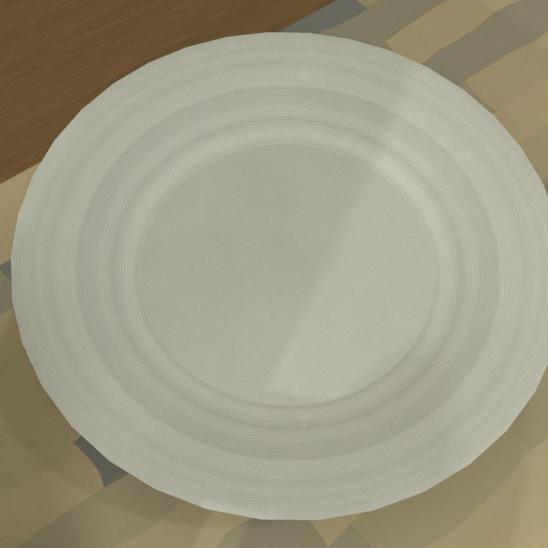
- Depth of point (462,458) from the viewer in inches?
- 9.4 inches
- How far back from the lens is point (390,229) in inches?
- 11.6 inches
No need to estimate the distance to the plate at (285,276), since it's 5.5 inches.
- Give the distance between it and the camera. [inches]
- 5.5 inches
